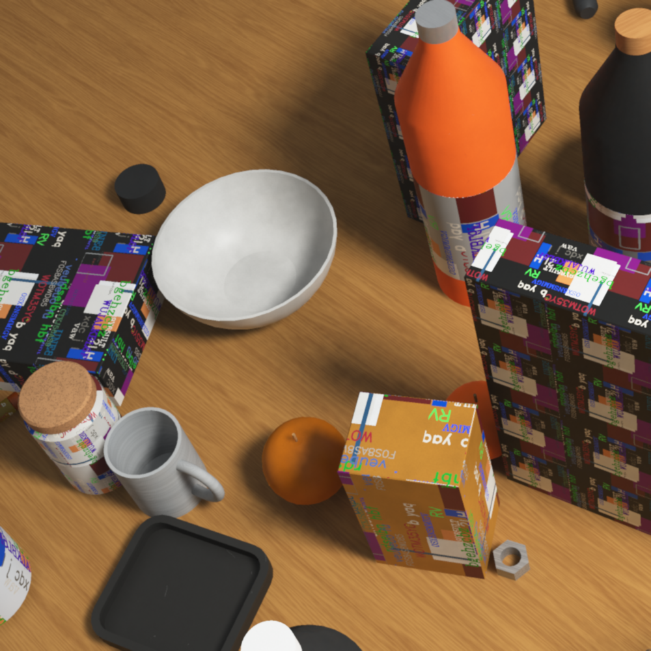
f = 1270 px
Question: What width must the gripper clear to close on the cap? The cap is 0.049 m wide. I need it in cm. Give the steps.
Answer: Physical size: about 4.9 cm (given)
Answer: 4.9 cm
